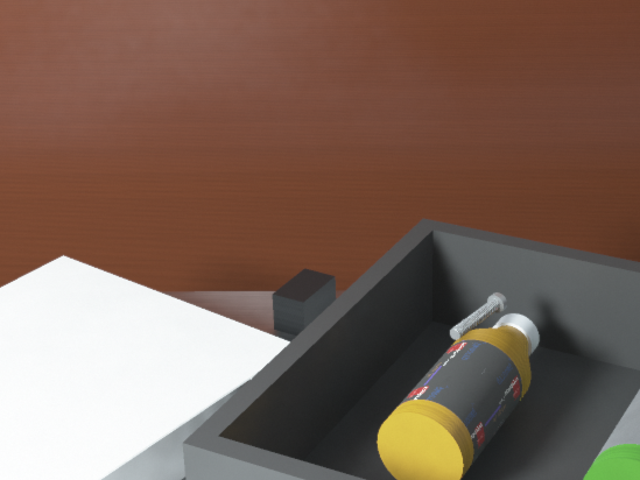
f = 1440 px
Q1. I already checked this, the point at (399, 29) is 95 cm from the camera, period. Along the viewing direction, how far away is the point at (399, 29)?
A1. 95 cm.

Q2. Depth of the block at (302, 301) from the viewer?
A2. 81.9 cm.

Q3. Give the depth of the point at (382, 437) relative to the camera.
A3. 68.7 cm.

